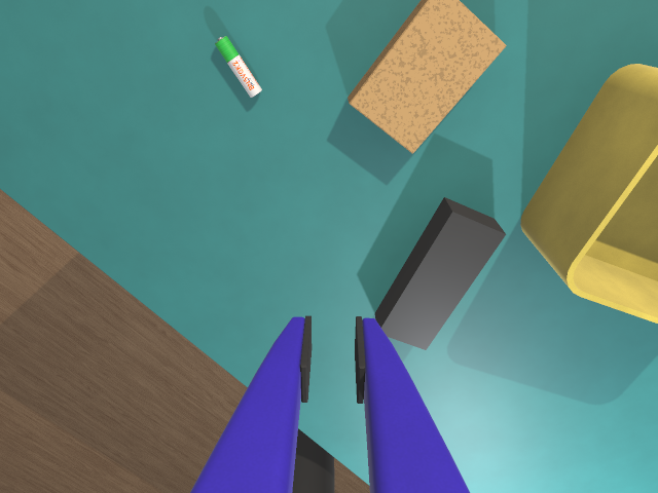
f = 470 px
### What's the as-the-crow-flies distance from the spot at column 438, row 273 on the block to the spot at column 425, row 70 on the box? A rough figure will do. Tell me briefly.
The distance is about 6 inches.

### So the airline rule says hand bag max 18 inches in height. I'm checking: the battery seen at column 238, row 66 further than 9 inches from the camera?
Yep

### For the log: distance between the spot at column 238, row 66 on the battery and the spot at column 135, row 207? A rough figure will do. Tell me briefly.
roughly 6 inches

